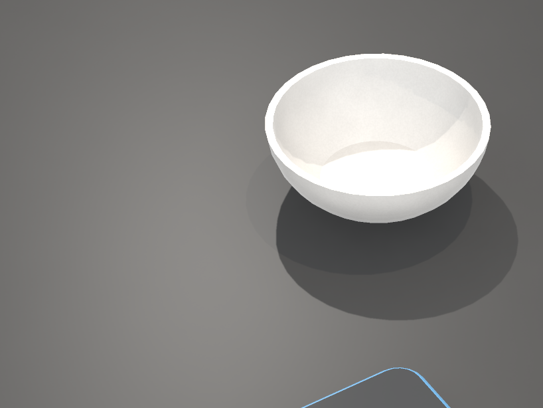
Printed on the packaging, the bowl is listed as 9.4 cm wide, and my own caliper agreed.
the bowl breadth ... 9.4 cm
